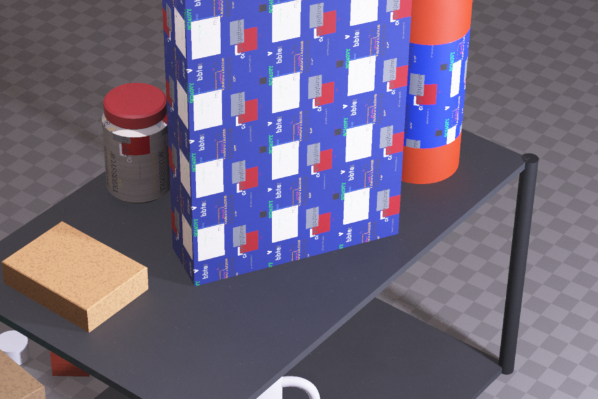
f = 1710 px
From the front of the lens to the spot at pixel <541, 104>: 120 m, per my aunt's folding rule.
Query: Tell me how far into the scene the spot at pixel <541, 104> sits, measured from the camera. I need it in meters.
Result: It looks closer to 2.16 m, so I'd double-check that 120 m.
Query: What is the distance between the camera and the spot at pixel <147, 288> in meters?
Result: about 1.45 m
